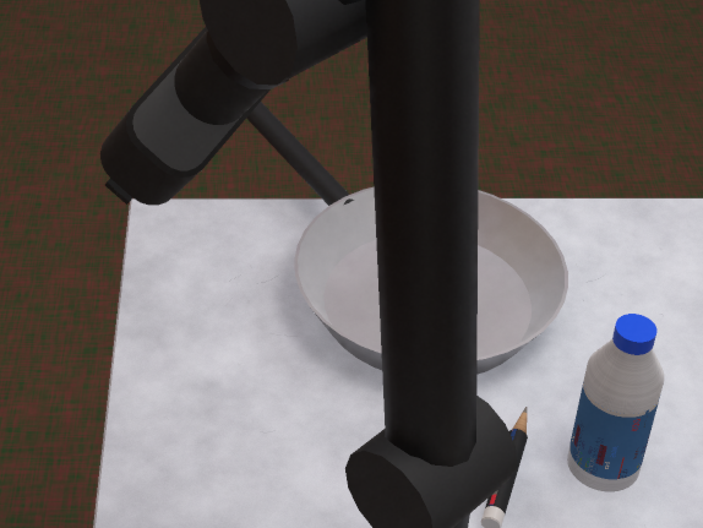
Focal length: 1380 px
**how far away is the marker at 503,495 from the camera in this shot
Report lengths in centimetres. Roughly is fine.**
106 cm

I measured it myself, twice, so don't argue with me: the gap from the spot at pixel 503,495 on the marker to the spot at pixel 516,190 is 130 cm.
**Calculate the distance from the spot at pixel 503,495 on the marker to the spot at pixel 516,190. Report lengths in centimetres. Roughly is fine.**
130 cm

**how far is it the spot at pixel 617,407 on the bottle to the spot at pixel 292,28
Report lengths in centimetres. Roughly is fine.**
43 cm

